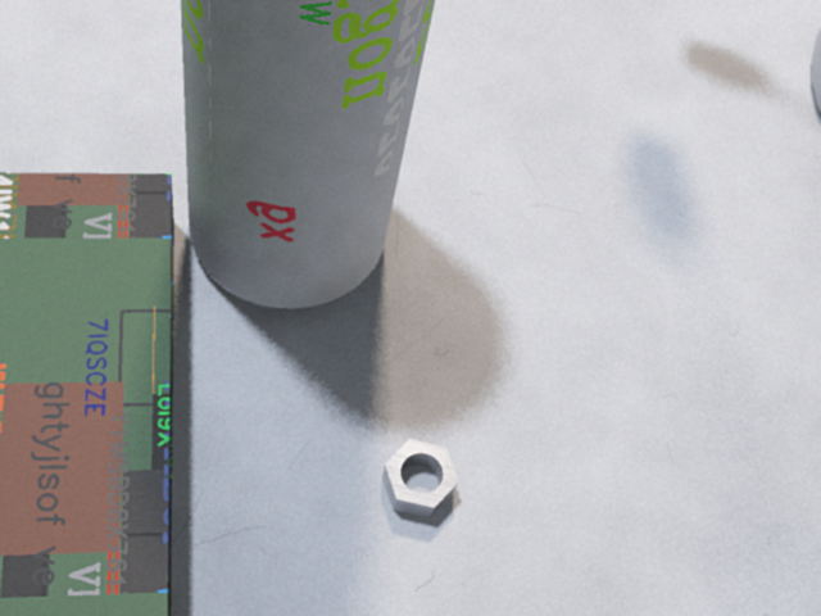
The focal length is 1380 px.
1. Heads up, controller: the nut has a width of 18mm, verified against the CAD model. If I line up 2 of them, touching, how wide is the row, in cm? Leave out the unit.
3.6
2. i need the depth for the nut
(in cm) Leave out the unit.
34.6
